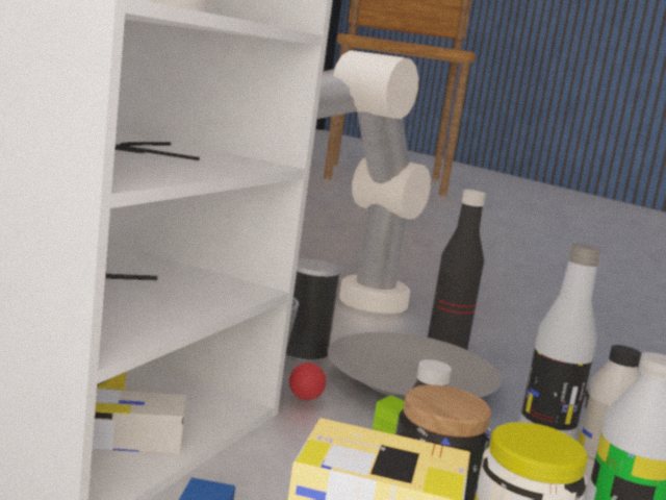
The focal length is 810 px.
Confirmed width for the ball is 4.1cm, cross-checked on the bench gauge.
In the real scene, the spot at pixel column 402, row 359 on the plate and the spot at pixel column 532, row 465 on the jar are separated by 52.5cm, point to point.
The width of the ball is 4.1cm.
